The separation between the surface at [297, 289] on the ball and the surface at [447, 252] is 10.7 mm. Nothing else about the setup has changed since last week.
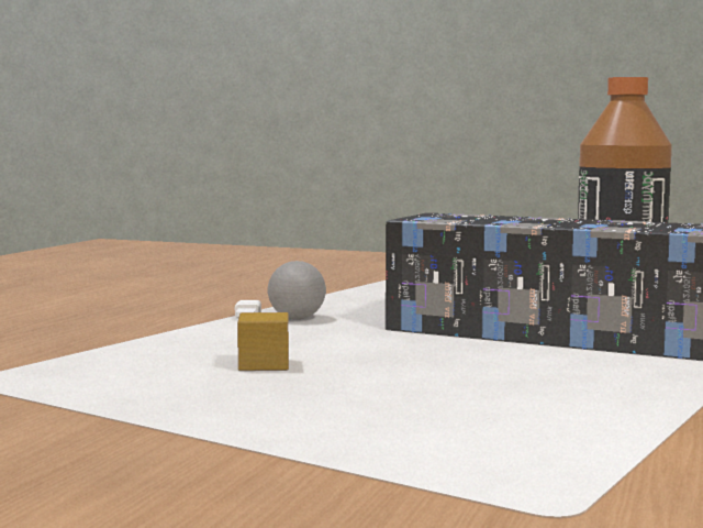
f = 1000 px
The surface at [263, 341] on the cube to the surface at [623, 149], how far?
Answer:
35.1 centimeters.
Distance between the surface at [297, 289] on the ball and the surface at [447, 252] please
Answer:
That 10.7 mm doesn't fit this picture. I'd estimate 10.7 centimeters.
